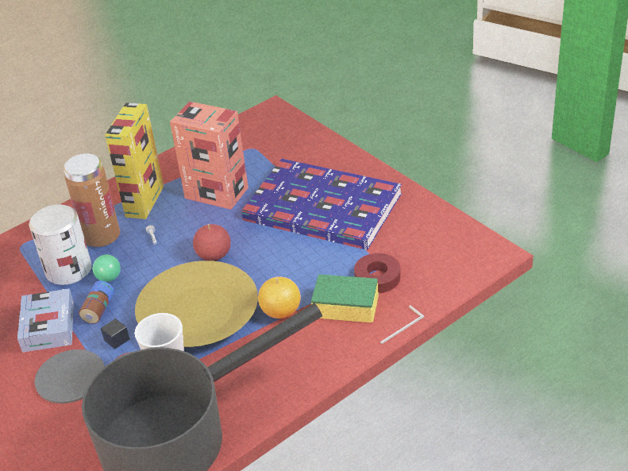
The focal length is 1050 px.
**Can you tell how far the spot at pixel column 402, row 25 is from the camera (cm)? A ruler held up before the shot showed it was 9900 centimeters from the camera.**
I think there's been a mix-up: it looks like 353 centimeters, not 9900 centimeters.

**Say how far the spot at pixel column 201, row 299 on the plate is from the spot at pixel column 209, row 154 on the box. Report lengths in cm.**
Roughly 25 centimeters.

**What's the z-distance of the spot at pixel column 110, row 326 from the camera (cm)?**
Roughly 154 centimeters.

